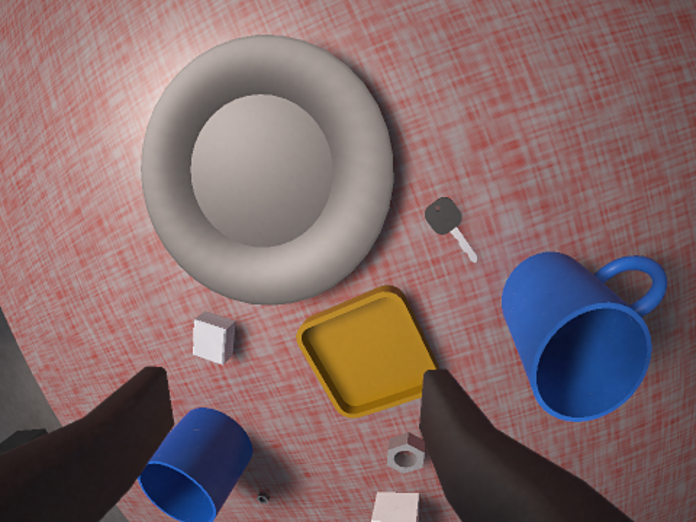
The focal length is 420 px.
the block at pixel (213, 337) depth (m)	0.33
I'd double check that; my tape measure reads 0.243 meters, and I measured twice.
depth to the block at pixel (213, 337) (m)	0.243
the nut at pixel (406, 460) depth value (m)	0.254
